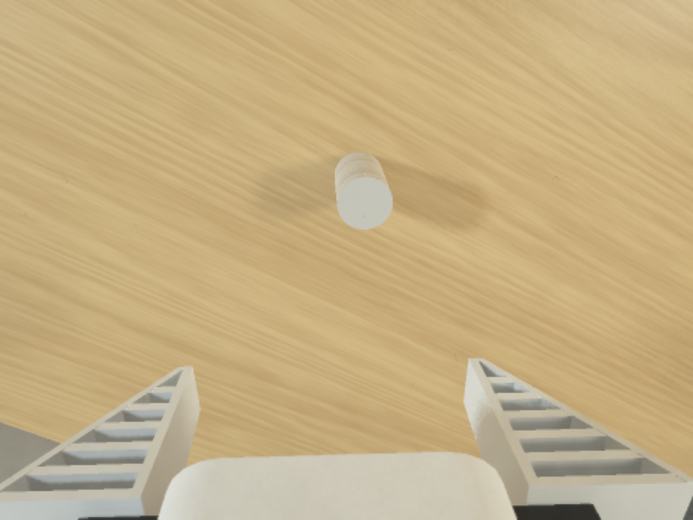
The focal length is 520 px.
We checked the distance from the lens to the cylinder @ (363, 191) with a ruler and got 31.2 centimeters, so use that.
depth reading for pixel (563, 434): 14.7 centimeters
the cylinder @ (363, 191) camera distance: 31.2 centimeters
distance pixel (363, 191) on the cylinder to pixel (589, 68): 17.3 centimeters
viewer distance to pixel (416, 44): 33.1 centimeters
